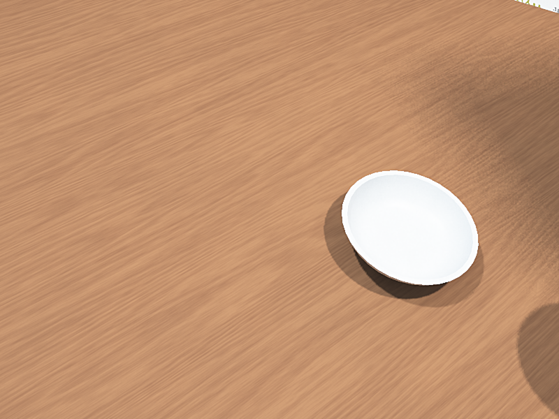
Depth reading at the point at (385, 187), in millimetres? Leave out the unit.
407
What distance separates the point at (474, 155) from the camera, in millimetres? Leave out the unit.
456
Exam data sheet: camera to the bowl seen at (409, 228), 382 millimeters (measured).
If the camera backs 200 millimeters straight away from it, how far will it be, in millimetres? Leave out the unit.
582
